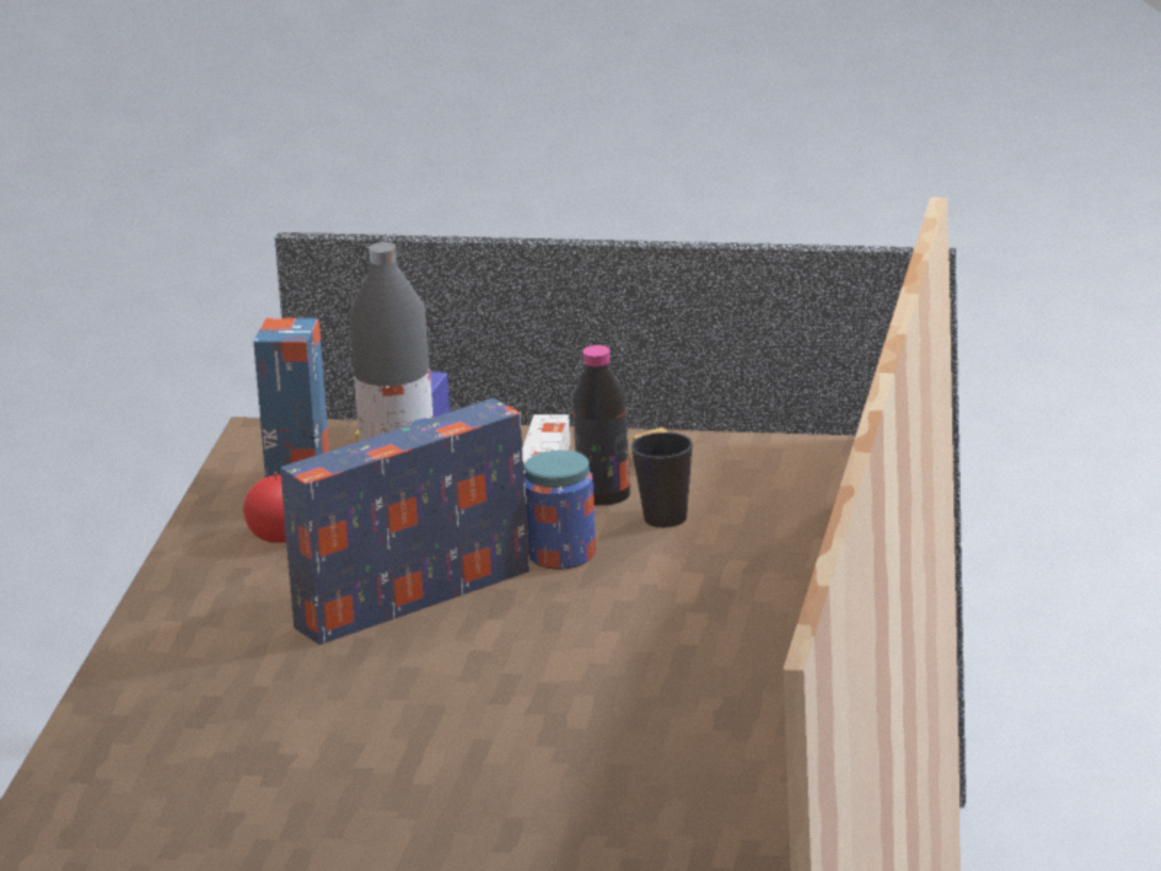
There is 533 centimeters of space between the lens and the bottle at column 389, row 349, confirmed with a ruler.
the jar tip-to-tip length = 13 centimeters
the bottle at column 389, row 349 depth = 533 centimeters
